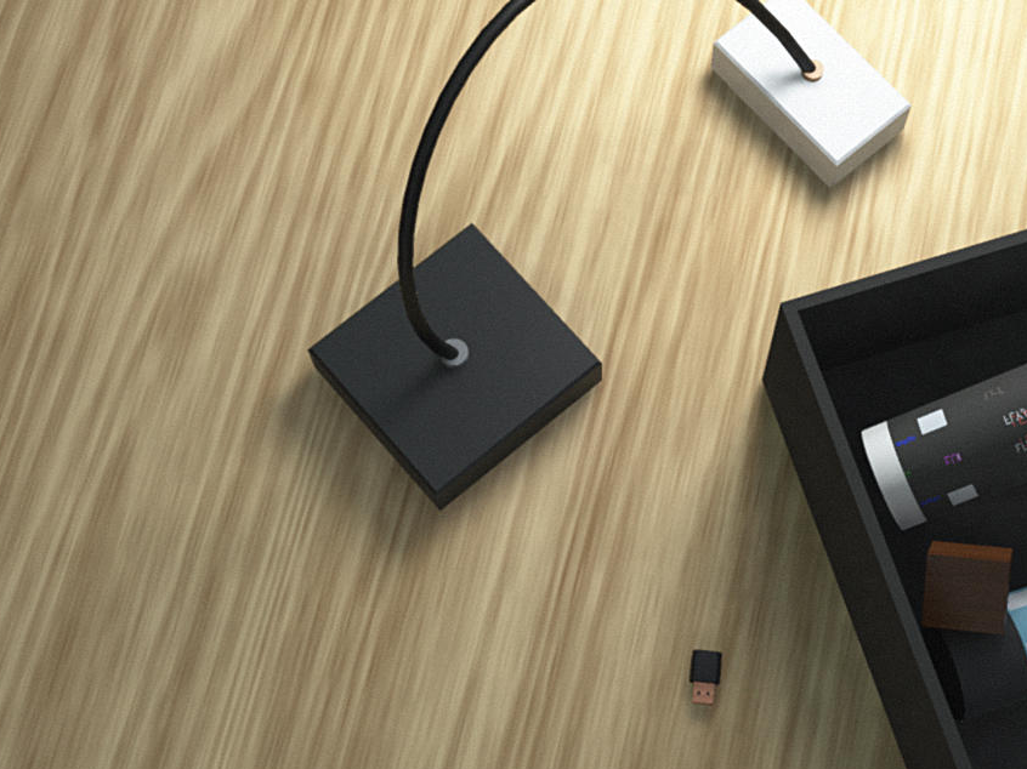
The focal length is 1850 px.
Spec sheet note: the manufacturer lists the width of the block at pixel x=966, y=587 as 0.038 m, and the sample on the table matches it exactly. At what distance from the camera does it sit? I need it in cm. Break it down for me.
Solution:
Real size ~ 3.8 cm (as stated)
Edges: (925, 583), (1007, 591)
Size in the image = sqrt((1007 - 925)**2 + (591 - 583)**2) = 82 px
Distance = focal length * real size / size in the image = 1850 * 3.8 / 82 = 85.7 cm
